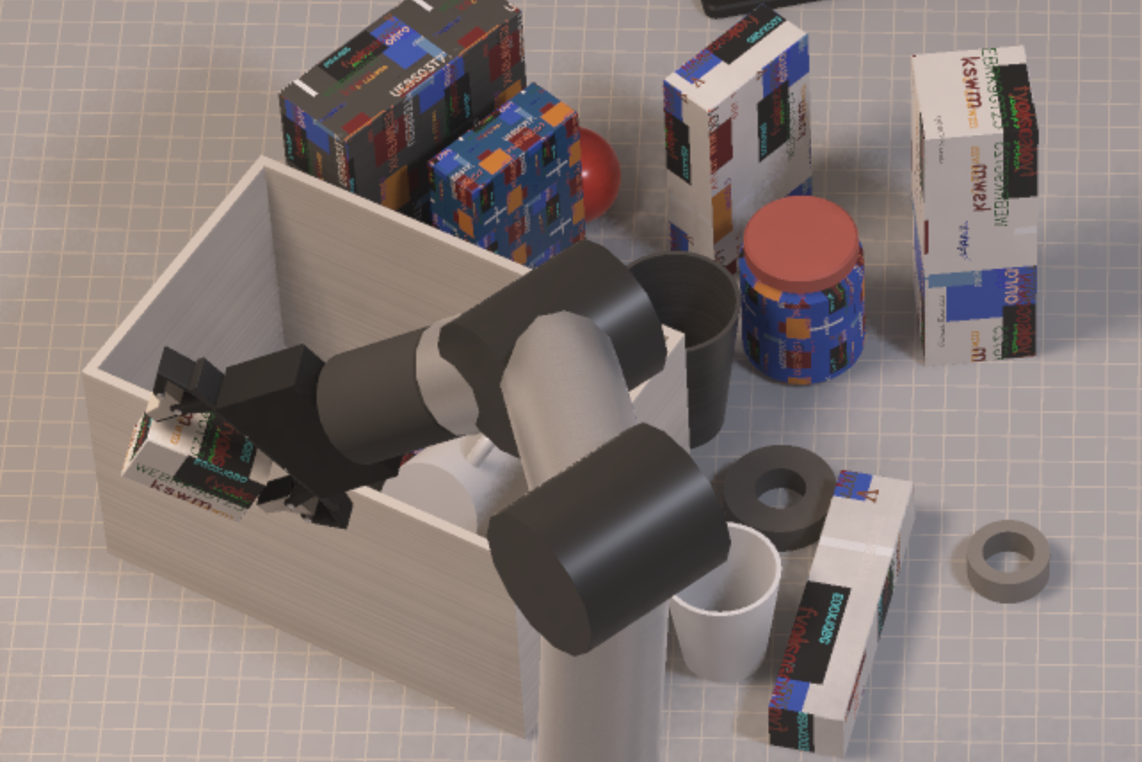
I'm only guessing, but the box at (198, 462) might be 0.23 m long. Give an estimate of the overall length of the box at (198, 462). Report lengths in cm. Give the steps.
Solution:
Depth ~ 407.4 cm
Endpoints: (133, 430), (266, 483)
Size in the image = sqrt((266 - 133)**2 + (483 - 430)**2) = 143 px
Focal length ~ 7310 px
Physical size = depth * size in the image / focal length = 407.4 * 143 / 7310 = 8.0 cm
